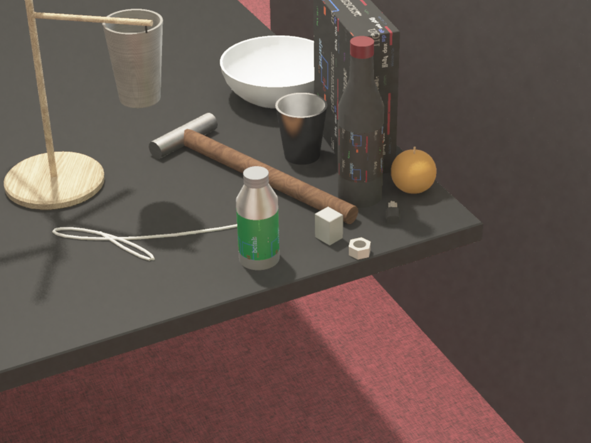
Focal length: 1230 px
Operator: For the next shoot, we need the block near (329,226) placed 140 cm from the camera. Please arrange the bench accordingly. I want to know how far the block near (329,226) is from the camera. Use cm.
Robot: 156 cm
